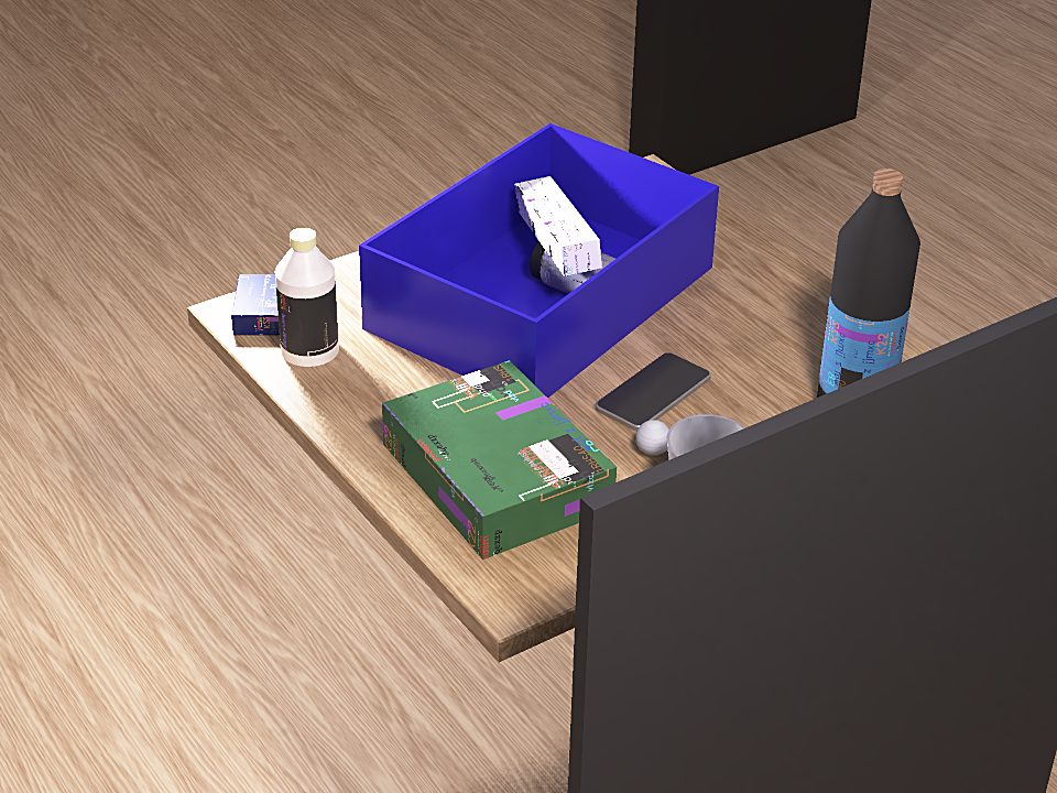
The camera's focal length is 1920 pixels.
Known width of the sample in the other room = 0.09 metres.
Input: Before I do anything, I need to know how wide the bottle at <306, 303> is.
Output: 0.07 metres
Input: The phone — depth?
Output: 2.22 metres
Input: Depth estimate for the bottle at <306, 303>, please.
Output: 2.21 metres
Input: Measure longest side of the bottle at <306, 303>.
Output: 0.17 metres
